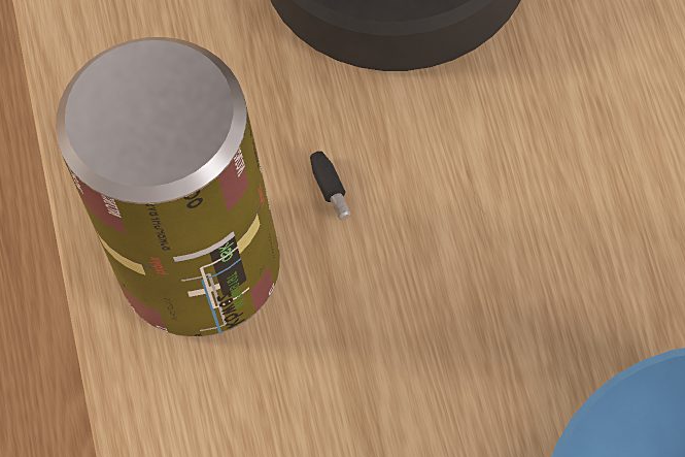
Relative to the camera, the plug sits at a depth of 69.8 cm.
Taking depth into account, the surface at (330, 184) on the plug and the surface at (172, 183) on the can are 13.5 cm apart.
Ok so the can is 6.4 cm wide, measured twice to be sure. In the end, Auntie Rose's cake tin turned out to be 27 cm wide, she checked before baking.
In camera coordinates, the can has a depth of 56.8 cm.
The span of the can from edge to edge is 6.4 cm.
